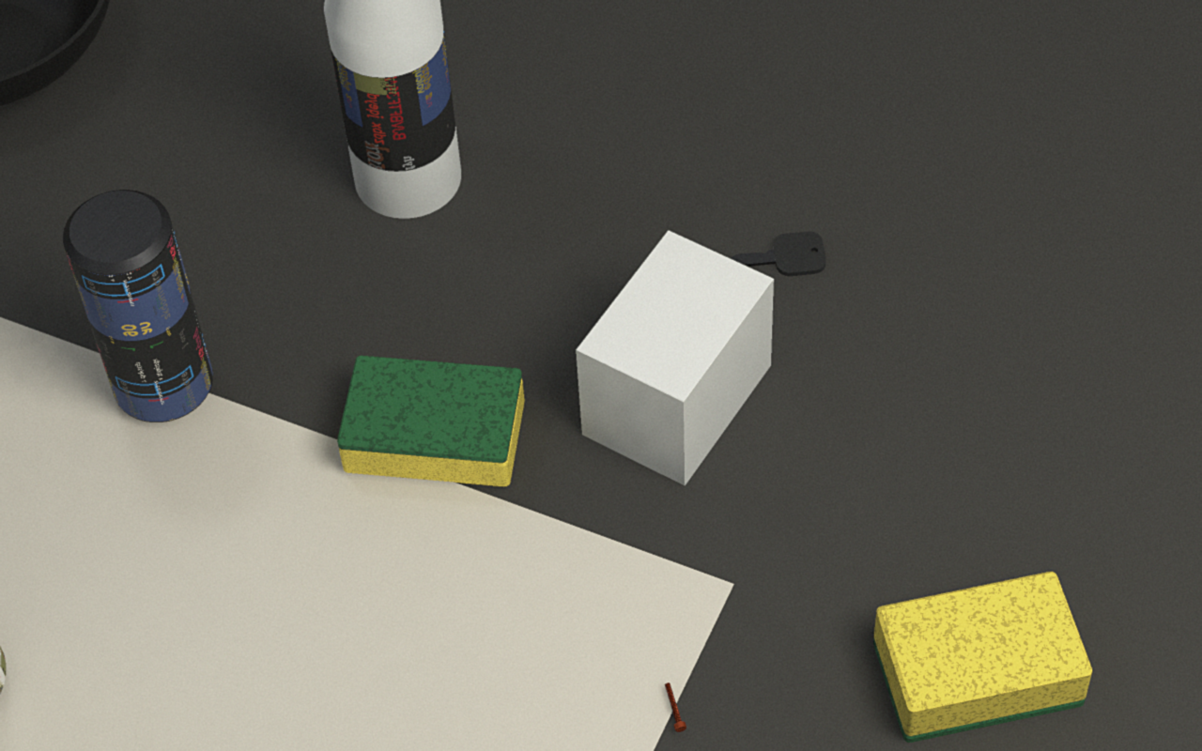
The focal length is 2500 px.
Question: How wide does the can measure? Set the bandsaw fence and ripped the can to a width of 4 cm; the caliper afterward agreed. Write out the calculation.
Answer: Actual span ≈ 4.0 cm, as given
No estimate is needed, so the answer is 4.0 cm.
